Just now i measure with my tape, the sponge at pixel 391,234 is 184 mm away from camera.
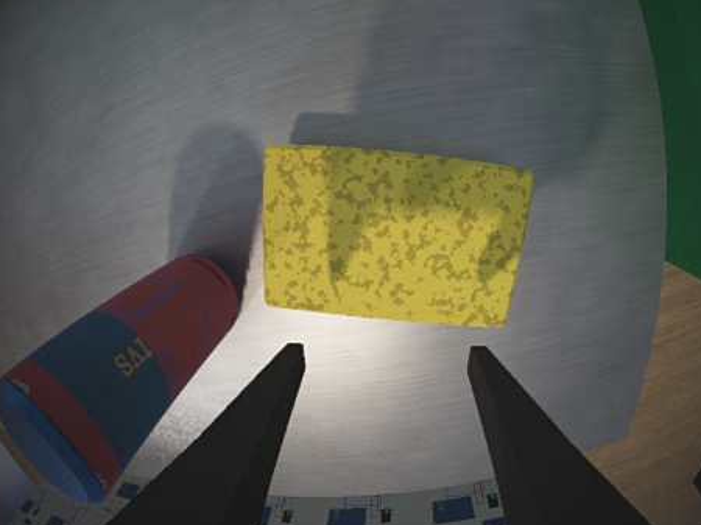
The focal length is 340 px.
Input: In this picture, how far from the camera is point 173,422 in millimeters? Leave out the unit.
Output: 320
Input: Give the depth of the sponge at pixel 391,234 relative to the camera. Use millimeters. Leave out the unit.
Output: 184
